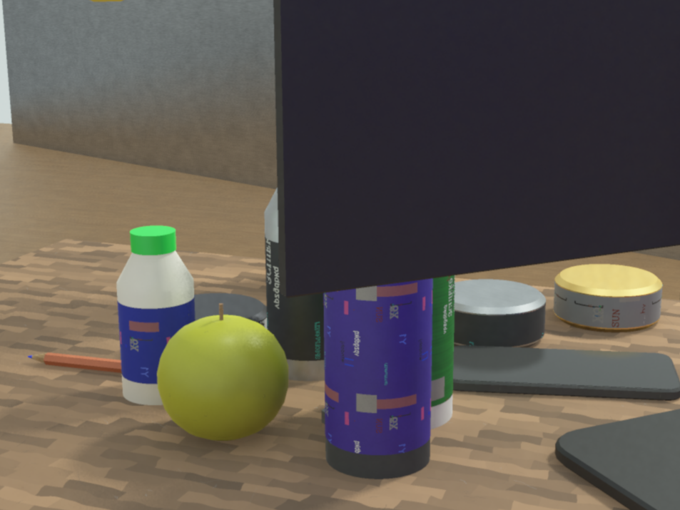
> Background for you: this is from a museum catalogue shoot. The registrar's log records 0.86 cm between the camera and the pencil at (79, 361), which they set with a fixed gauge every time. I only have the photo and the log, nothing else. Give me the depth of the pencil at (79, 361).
Roughly 0.86 m. The 0.86 cm figure must have the wrong number or unit.
